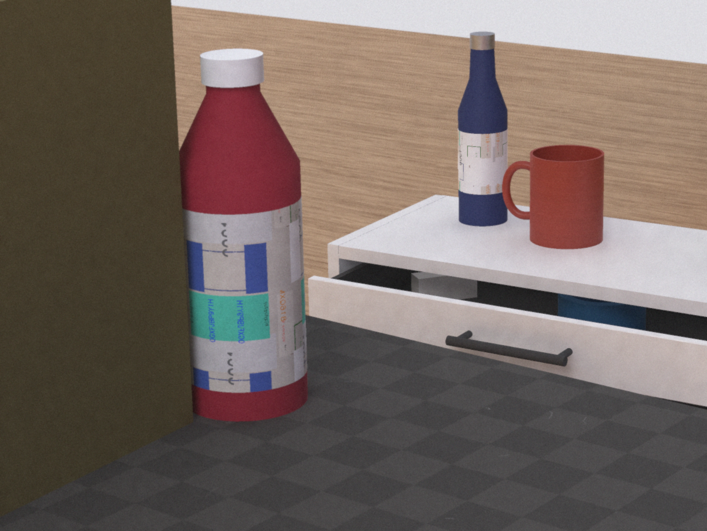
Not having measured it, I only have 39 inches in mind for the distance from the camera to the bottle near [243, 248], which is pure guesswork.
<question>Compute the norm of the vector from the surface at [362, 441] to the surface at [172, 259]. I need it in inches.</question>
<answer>Roughly 4.9 inches</answer>
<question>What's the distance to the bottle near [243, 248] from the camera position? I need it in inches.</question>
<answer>Roughly 34.5 inches</answer>
